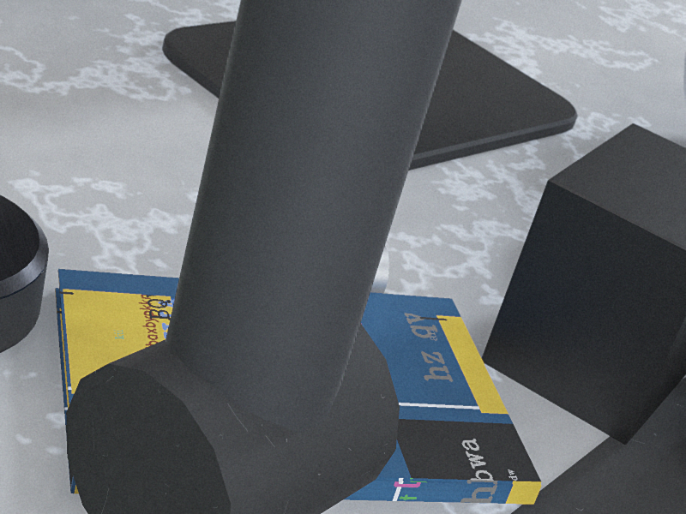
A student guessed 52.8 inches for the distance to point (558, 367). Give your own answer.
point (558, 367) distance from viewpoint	21.9 inches
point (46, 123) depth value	26.1 inches
